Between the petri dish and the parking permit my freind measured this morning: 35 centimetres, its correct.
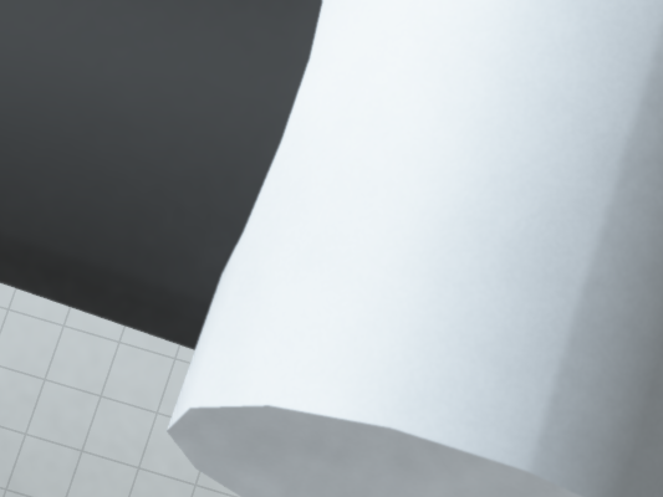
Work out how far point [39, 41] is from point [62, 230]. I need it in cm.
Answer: 3.5 centimetres
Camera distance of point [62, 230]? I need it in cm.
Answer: 42.3 centimetres
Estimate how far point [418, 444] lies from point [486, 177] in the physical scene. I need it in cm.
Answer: 4.3 centimetres
